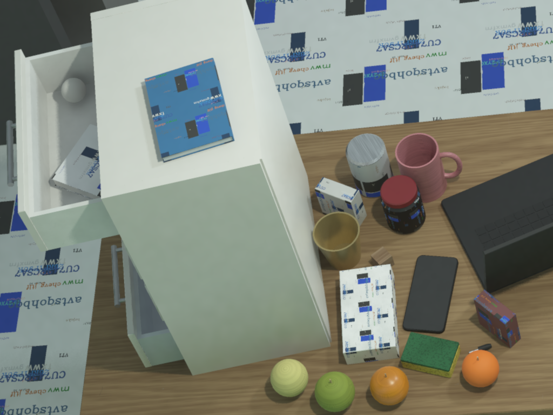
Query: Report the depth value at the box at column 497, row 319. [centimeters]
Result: 305 centimeters.
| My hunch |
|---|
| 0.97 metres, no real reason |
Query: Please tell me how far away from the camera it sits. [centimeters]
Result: 305 centimeters.
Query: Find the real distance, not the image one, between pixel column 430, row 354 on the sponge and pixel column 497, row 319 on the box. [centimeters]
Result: 14 centimeters.
